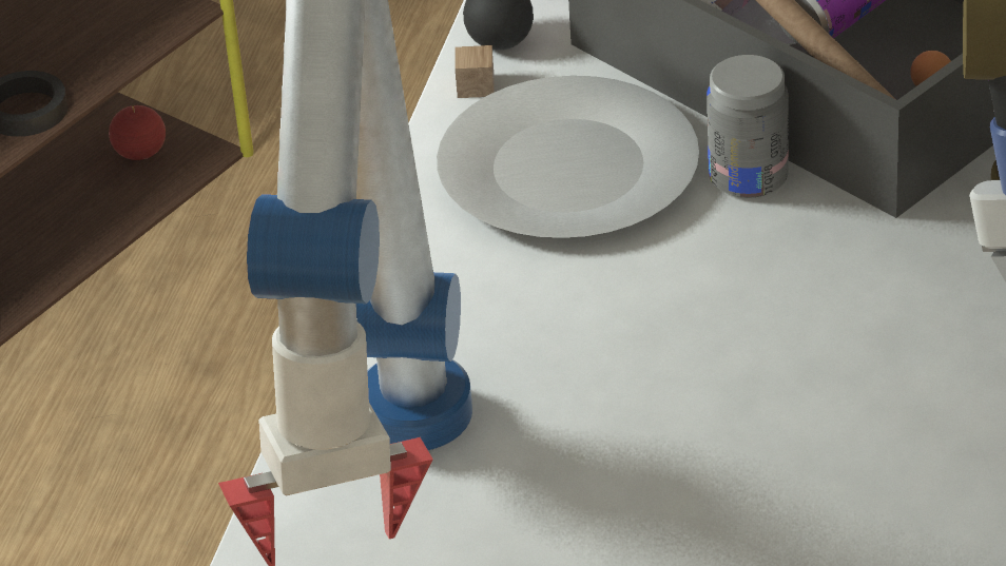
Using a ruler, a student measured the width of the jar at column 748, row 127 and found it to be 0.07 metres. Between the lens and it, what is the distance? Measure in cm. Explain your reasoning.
Actual size = 7.0 cm (as stated)
Endpoints: (708, 127), (787, 125)
Apparent size = √((787 − 708)² + (127 − 125)²) = 79 px
Focal length ≈ 3190 px
Distance = focal length × actual size ÷ apparent size = 3190 × 7.0 ÷ 79 = 282.7 cm
